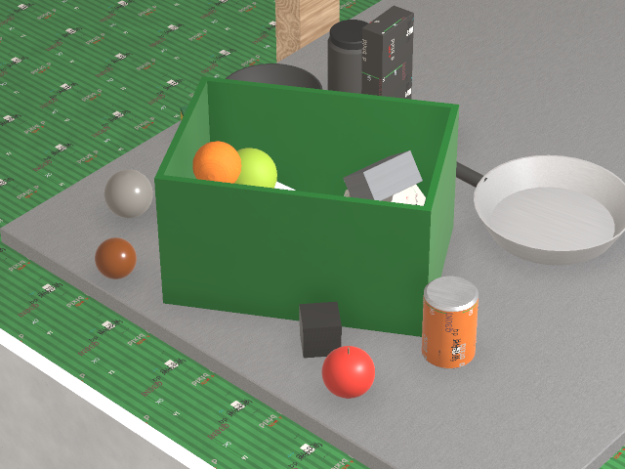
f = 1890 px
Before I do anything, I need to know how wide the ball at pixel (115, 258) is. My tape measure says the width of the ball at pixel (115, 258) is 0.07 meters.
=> 0.07 meters
